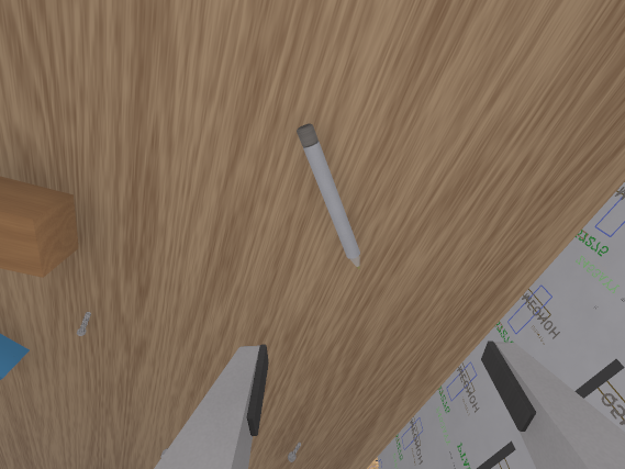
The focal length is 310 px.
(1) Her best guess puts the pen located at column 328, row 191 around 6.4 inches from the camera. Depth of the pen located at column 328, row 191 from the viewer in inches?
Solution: Around 7.5 inches
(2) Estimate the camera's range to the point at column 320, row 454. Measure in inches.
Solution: Around 14.9 inches
